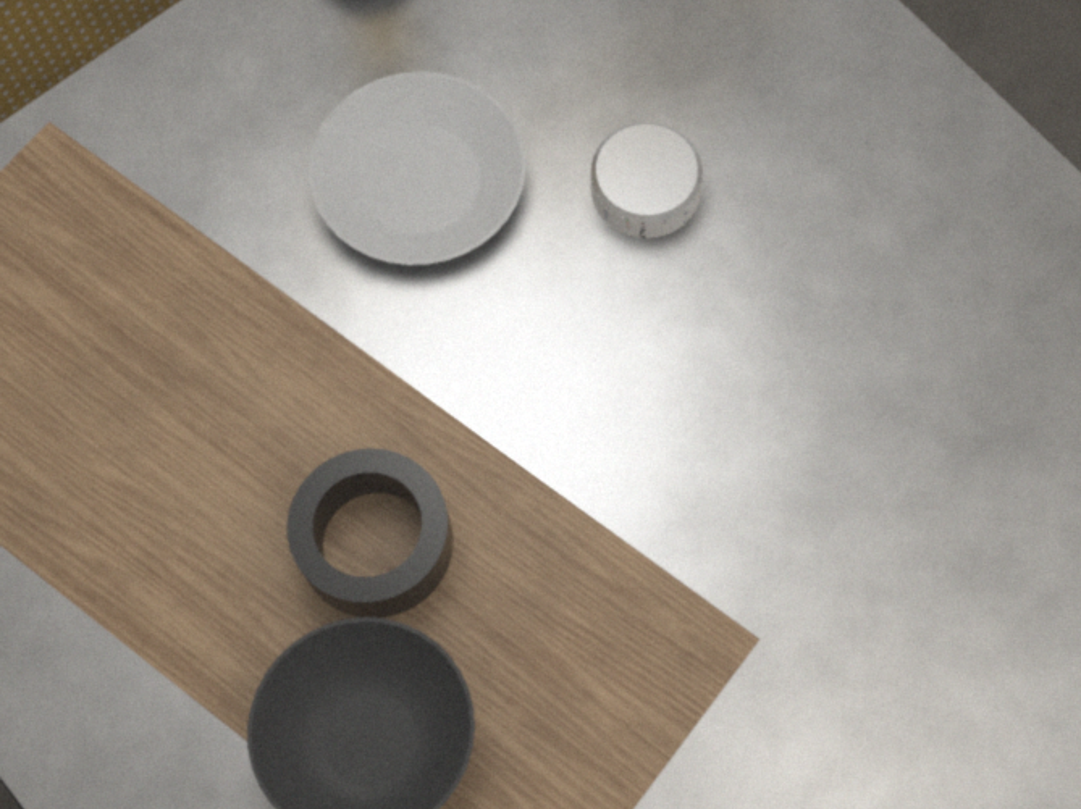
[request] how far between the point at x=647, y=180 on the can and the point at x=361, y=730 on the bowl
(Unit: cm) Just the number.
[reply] 45.9
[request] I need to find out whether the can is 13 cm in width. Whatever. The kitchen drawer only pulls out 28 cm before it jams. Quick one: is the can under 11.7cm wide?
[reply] Yep.
